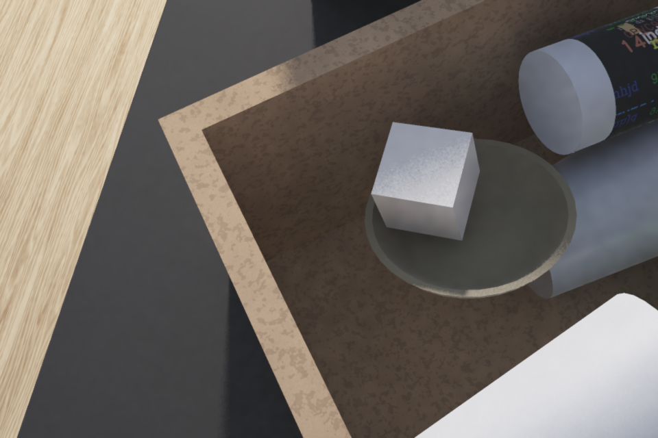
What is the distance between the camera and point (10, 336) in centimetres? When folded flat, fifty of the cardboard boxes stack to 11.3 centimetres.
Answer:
109.7
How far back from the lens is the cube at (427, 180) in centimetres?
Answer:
31.3
